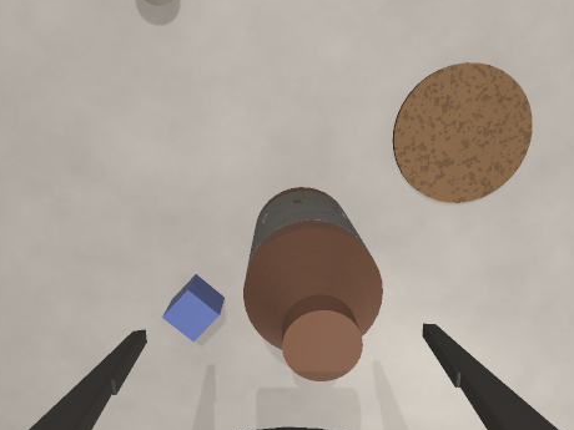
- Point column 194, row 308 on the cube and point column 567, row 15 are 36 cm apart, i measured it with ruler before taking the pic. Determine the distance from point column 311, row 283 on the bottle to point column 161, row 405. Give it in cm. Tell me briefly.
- Straight line: 27.6 centimeters.
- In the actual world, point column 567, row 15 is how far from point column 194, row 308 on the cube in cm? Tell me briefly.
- Based on your figure, 36 centimeters.
